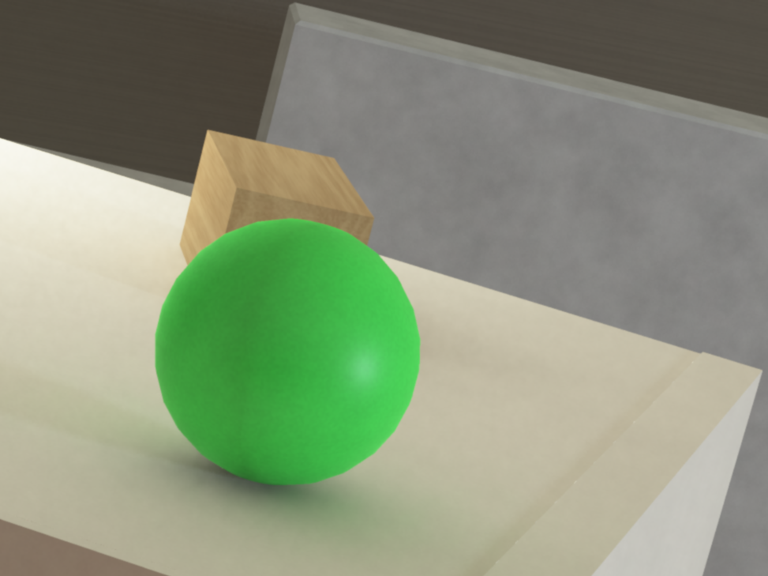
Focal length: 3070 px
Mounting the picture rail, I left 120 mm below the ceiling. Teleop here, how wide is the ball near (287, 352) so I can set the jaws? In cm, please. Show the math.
Depth ≈ 55.0 cm
Edge pixels: (155, 352), (419, 352)
Size in pixels = 419 - 155 = 264 px
Real size = depth · size in pixels / focal length = 55.0 · 264 / 3070 = 4.7 cm
